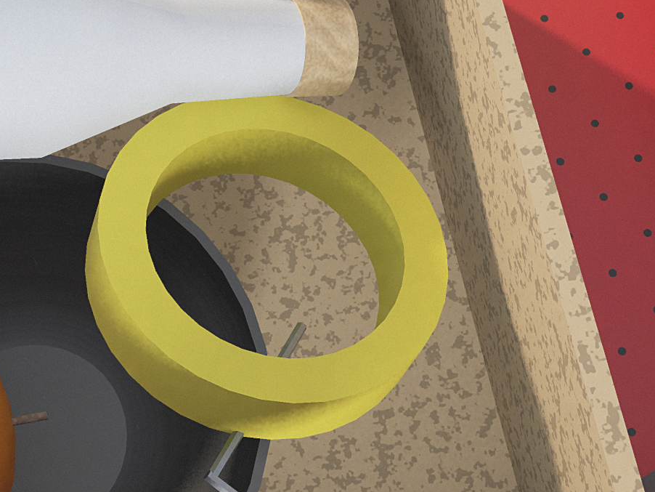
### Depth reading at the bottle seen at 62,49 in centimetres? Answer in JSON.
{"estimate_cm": 37.9}

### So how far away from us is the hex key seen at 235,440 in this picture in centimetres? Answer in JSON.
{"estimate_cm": 40.5}

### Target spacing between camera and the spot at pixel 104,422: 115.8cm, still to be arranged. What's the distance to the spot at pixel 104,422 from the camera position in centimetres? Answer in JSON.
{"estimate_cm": 47.5}

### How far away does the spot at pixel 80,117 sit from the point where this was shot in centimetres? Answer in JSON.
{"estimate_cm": 39.2}

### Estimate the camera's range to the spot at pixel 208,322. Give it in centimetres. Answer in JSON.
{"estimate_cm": 45.8}

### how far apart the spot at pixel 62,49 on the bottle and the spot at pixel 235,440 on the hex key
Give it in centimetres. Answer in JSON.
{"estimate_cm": 11.6}

